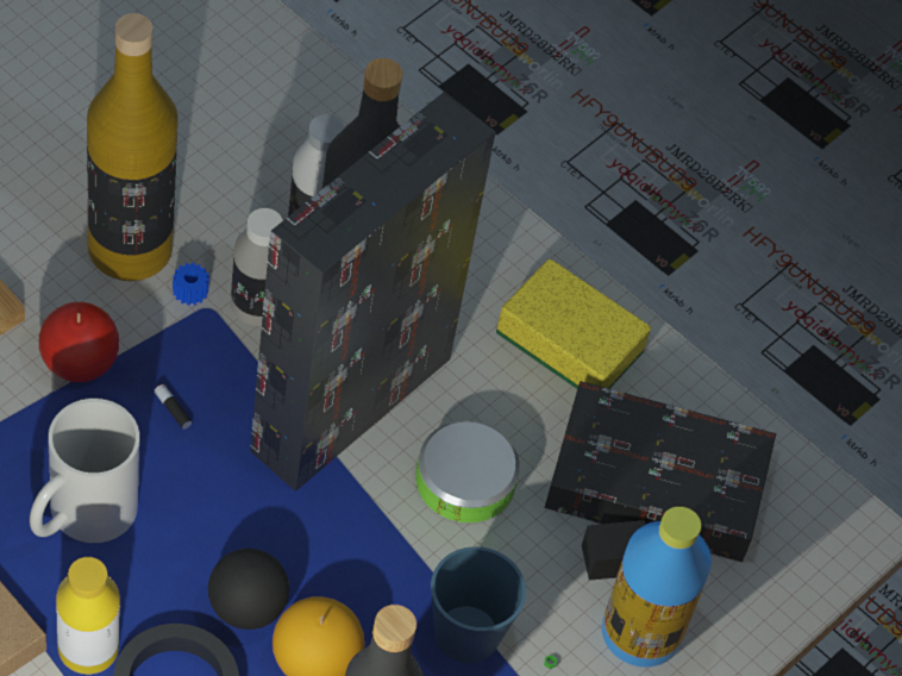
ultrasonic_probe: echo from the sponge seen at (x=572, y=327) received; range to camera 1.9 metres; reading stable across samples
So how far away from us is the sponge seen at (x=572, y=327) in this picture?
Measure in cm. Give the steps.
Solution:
Depth ≈ 190.0 cm (from the question)
There's nothing to calculate: the depth is 190.0 cm.
